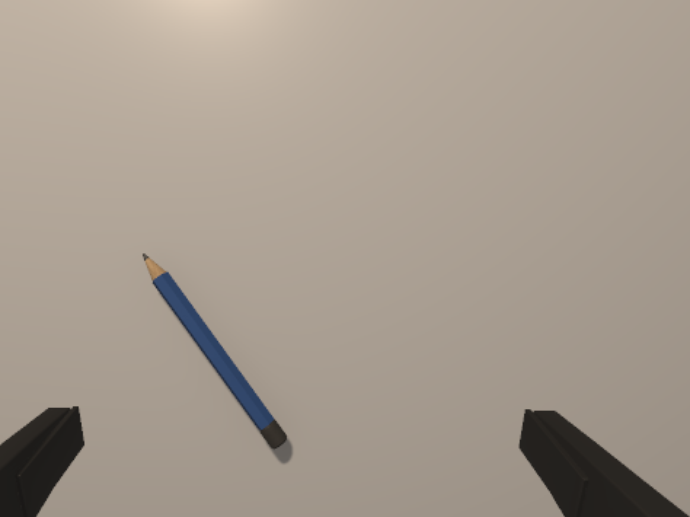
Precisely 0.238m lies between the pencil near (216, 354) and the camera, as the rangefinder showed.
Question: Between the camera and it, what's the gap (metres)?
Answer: 0.238

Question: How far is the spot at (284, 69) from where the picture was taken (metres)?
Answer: 0.255

